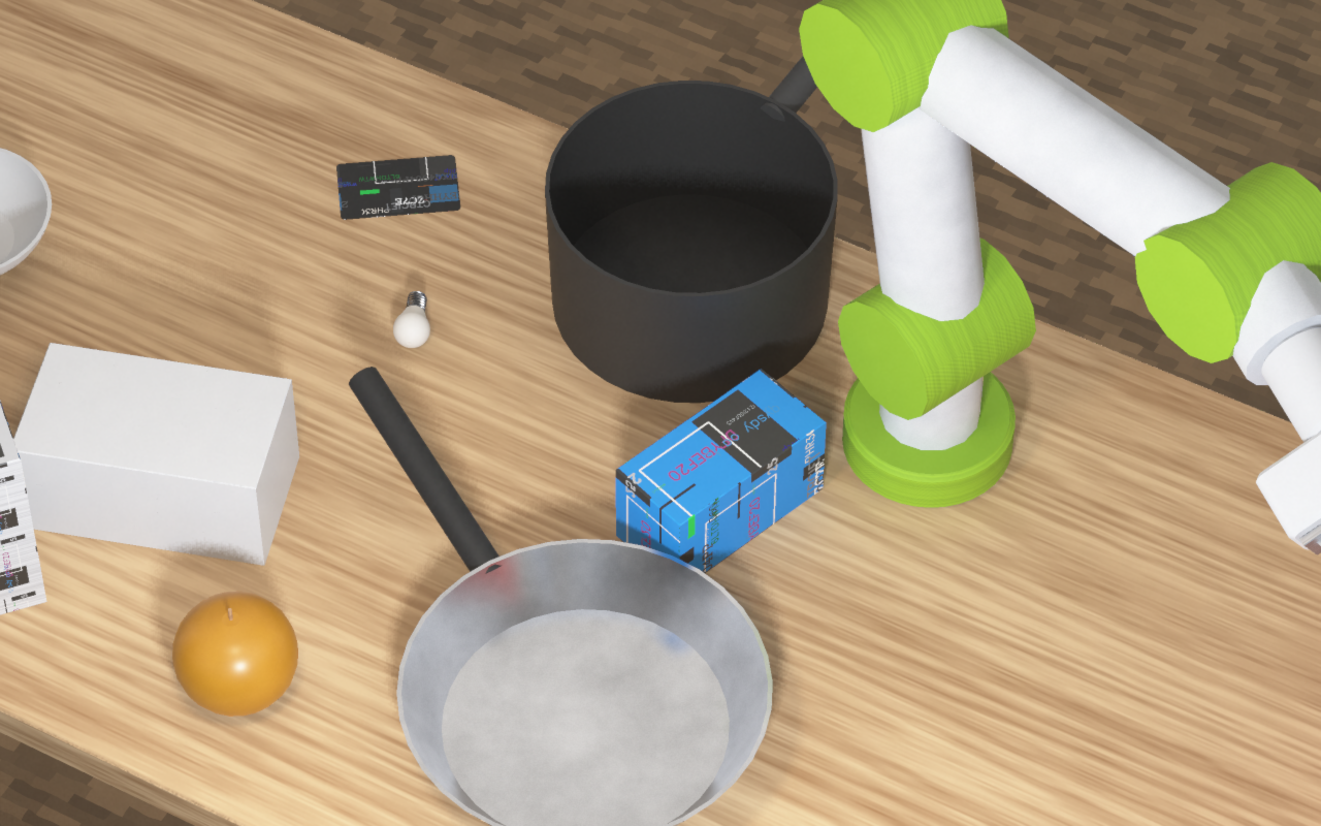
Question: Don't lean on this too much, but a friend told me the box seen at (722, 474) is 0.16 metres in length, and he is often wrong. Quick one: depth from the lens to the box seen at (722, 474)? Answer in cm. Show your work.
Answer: Real size ≈ 14.9 cm
Opposite edges: (630, 542), (813, 412)
Size in pixels = √((813 - 630)² + (542 - 412)²) = 224 px
Focal length ≈ 4180 px
Distance from the camera = focal length · real size / size in pixels = 4180 · 14.9 / 224 = 278.0 cm
